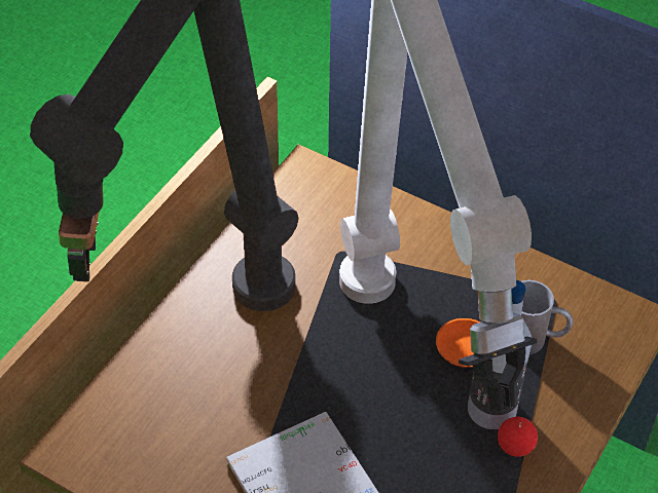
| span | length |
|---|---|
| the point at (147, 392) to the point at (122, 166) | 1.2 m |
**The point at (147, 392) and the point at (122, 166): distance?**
1.2 m

